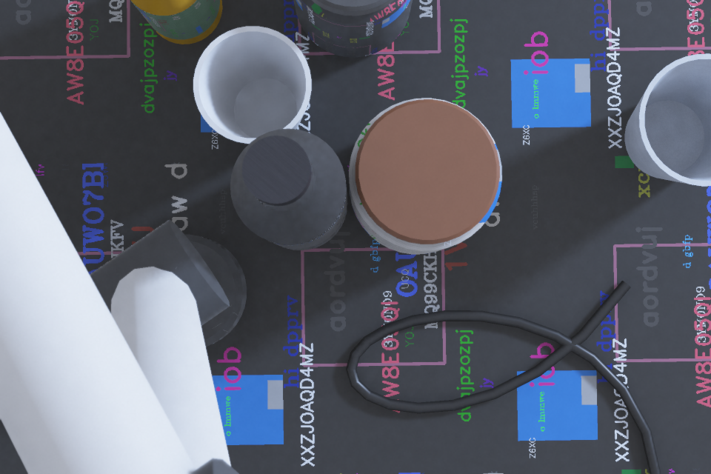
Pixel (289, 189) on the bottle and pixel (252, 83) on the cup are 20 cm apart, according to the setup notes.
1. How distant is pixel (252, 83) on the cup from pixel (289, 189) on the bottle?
20 cm
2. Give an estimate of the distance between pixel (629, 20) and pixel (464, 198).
about 16.8 cm
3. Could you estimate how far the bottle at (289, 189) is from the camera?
about 42 cm
